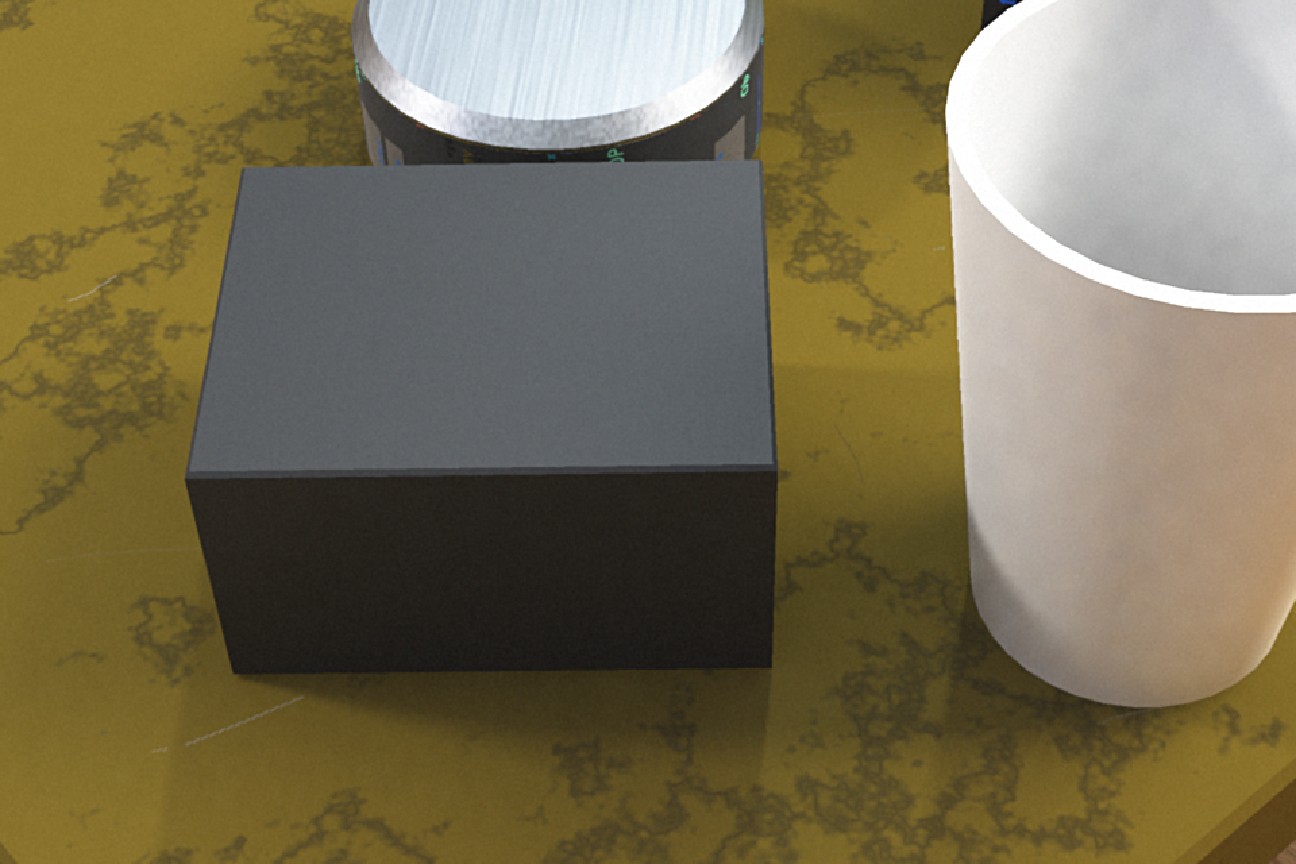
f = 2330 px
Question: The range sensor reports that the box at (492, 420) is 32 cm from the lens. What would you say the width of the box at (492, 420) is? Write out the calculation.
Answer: Depth = 32.0 cm (from the question)
Edge pixels: (195, 422), (774, 413)
Apparent size = √((774 - 195)² + (422 - 413)²) = 579 px
Real size = depth × apparent size / focal length = 32.0 × 579 / 2330 = 8.0 cm
